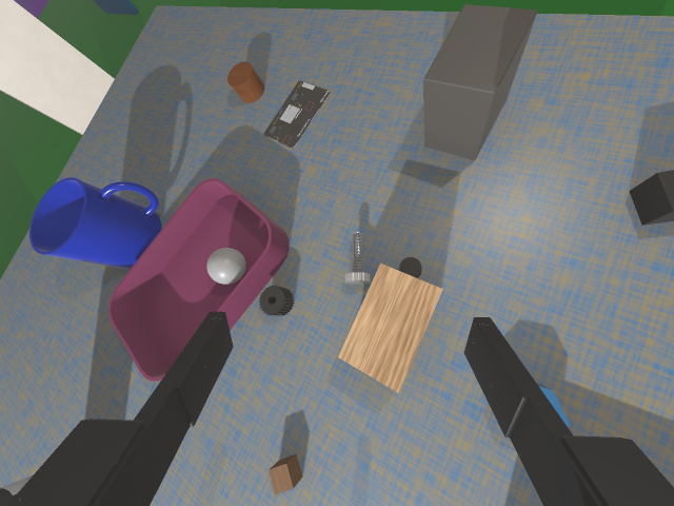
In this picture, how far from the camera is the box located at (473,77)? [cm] 19.5
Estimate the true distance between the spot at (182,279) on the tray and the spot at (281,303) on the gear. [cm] 15.4
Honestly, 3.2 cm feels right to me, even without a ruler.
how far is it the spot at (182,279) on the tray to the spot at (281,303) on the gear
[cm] 15.4
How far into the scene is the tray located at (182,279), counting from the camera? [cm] 34.1
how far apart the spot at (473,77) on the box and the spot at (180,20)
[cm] 55.1
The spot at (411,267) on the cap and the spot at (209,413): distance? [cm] 26
